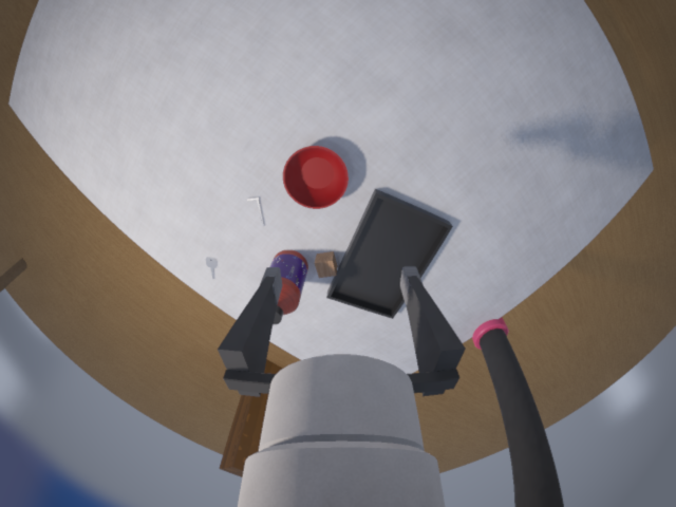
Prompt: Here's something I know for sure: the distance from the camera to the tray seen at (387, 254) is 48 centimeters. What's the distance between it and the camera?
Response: 48 centimeters

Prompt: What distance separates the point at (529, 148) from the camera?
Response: 36.2 centimeters

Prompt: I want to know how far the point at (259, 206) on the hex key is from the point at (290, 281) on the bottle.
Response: 13.8 centimeters

